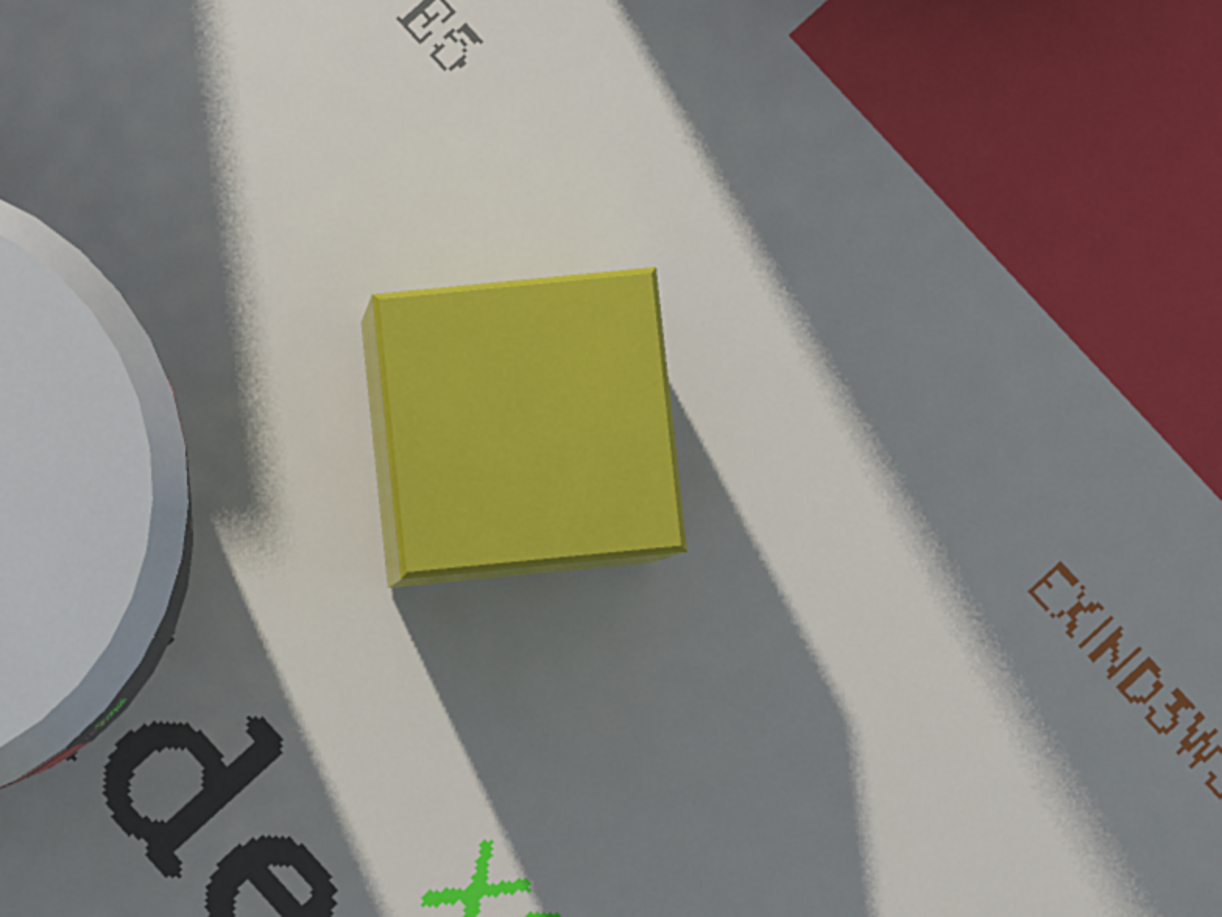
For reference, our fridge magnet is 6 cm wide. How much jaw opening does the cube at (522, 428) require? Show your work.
Distance from the camera ≈ 48.7 cm
Endpoints: (372, 442), (670, 412)
Apparent span = √((670 - 372)² + (442 - 412)²) = 300 px
Focal length ≈ 3660 px
Real span = distance from the camera · apparent span / focal length = 48.7 · 300 / 3660 = 4.0 cm
